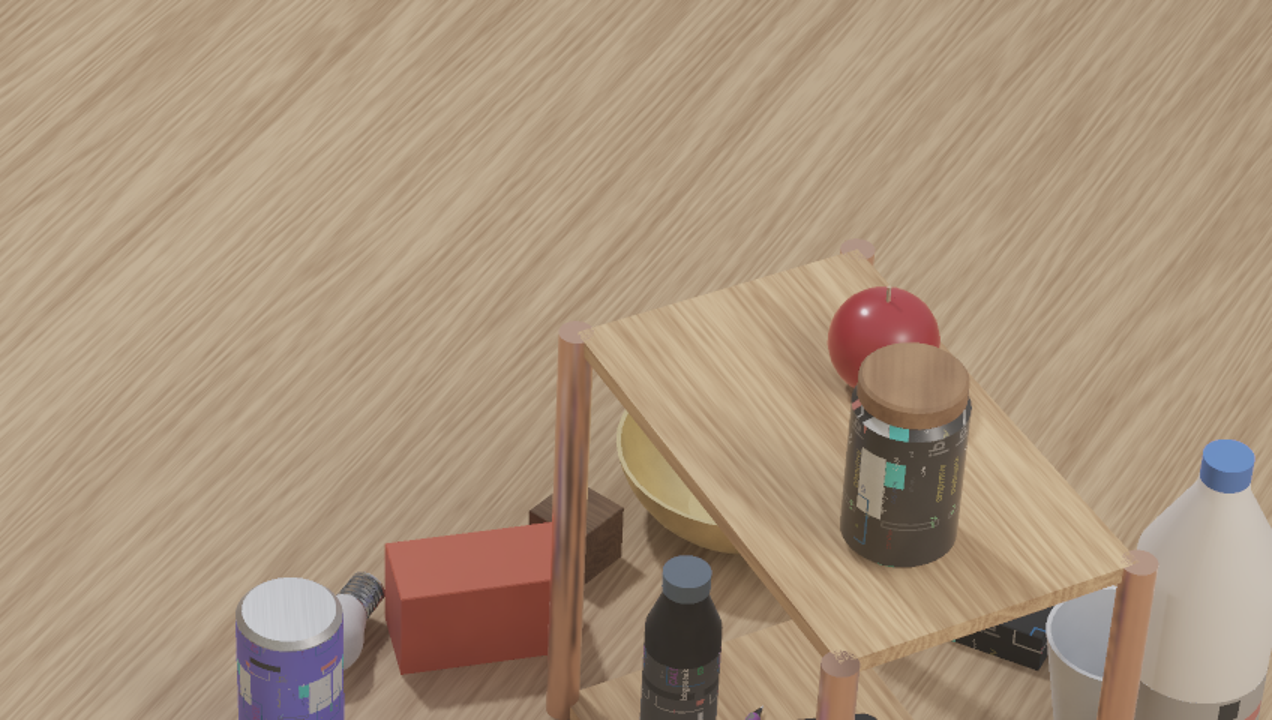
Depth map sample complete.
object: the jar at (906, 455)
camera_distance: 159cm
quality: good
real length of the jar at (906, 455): 9cm
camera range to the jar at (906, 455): 159cm
